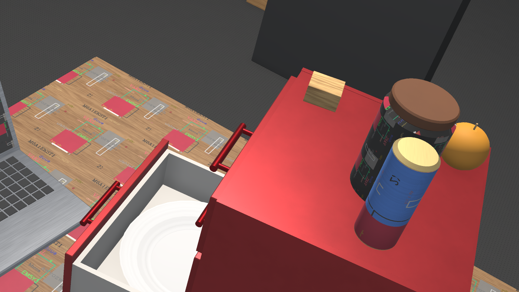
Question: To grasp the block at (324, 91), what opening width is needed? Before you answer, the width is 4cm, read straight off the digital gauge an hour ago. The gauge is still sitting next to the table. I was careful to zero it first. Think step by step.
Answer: True size = 4.0 cm (your figure)
So the width is 4.0 cm.
